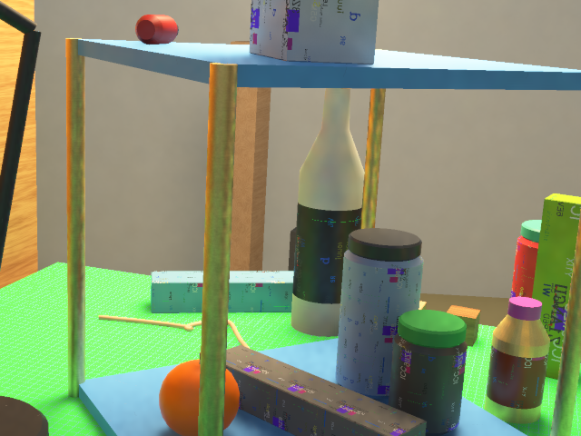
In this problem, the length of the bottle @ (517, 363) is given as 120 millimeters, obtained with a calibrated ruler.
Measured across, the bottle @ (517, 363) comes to 52 millimeters.
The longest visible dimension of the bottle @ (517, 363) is 120 millimeters.
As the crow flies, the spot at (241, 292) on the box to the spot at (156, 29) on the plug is 447 millimeters.
